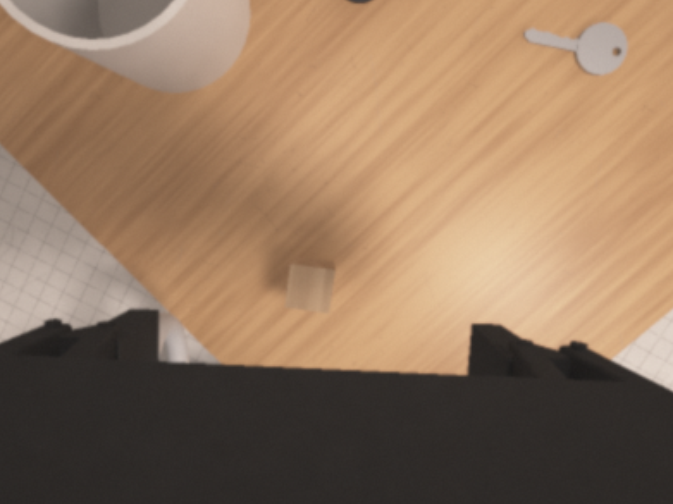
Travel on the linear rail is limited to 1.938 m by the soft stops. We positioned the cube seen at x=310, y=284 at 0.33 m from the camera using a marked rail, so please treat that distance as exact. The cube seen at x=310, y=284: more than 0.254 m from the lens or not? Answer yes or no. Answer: yes
